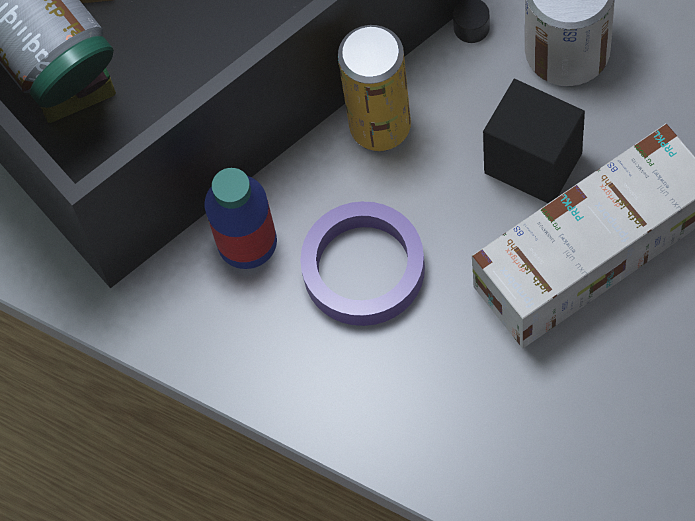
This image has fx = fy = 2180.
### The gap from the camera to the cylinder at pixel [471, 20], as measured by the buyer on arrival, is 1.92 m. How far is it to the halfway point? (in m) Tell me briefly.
It works out to 0.96 m.

